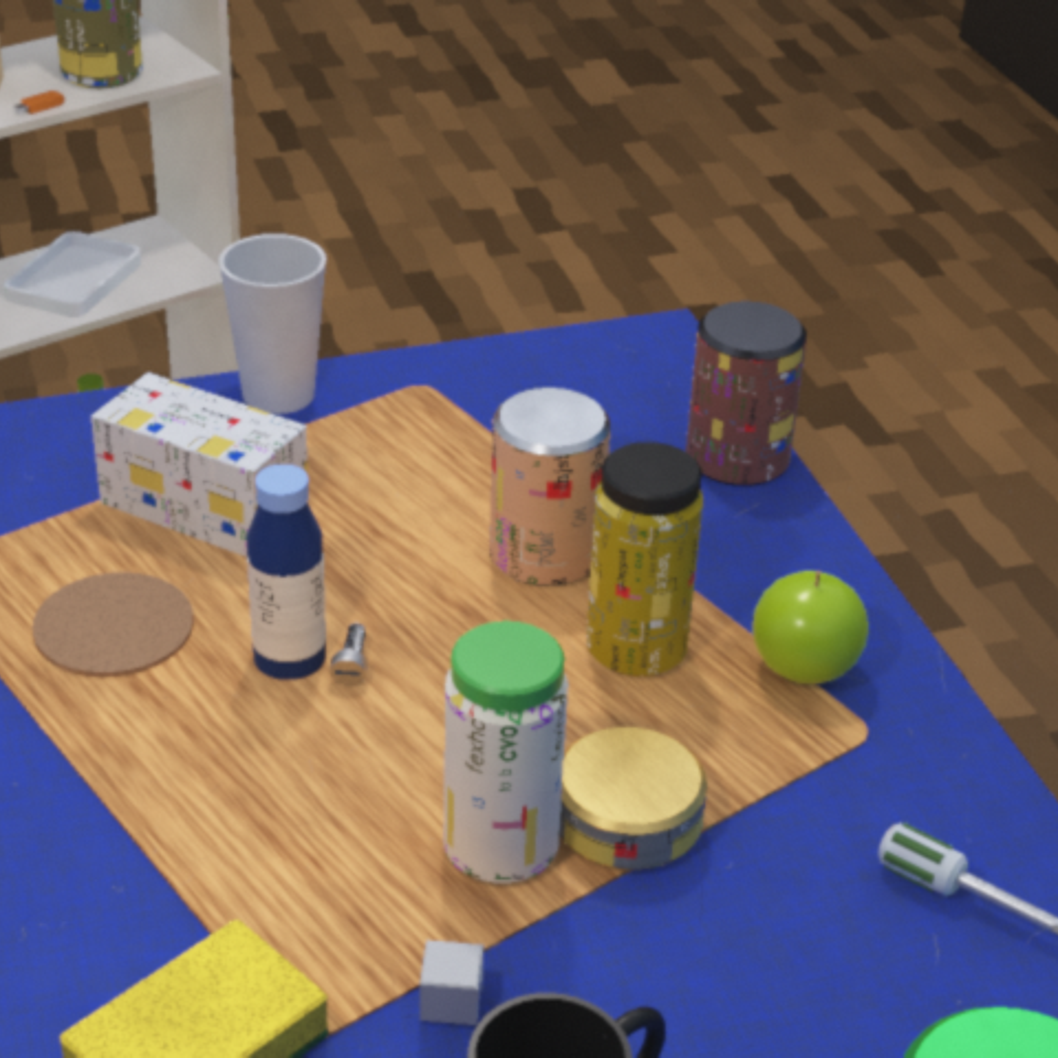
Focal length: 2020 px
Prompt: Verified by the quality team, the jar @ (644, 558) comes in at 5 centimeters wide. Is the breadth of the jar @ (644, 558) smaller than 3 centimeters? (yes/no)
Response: No.

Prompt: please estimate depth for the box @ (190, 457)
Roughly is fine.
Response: The depth is 107 centimeters.

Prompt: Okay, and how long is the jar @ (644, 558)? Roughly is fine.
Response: 12 centimeters end to end.

